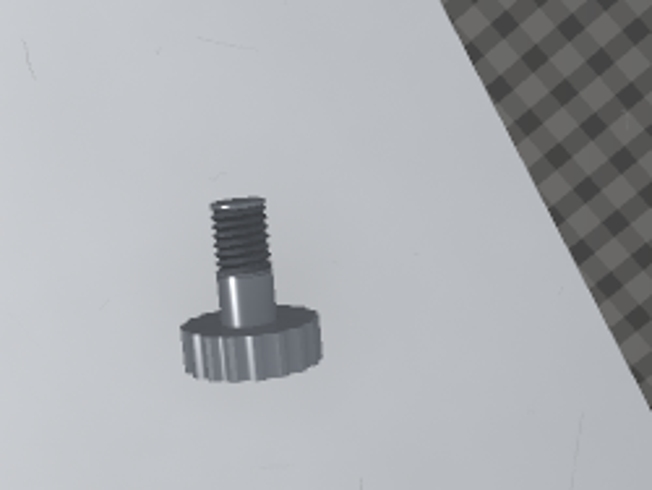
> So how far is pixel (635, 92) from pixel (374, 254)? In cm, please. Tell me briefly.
10.6 centimetres
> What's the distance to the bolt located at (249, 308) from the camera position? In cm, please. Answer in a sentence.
It's roughly 36.8 centimetres from the lens.
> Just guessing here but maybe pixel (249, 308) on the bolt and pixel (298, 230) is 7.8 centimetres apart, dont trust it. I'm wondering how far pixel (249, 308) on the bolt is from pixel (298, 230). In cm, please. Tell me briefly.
Just about 4.3 centimetres.
